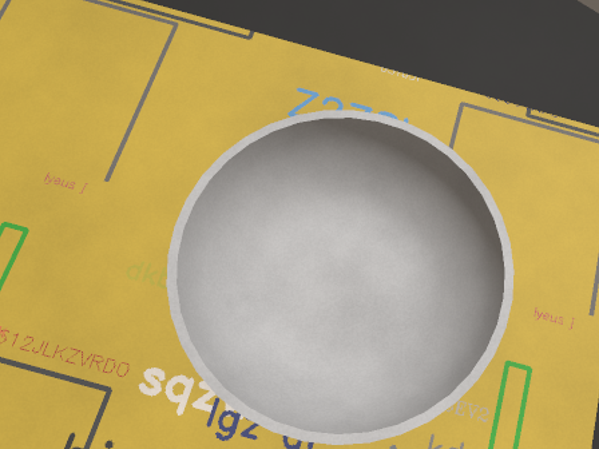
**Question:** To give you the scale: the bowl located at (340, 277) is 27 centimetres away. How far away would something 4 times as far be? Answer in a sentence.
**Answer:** Going by the figure you gave, it's 108 centimetres.

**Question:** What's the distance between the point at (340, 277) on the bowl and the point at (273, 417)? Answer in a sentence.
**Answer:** Measured point to point, the point at (340, 277) on the bowl and the point at (273, 417) are 7.3 centimetres apart.

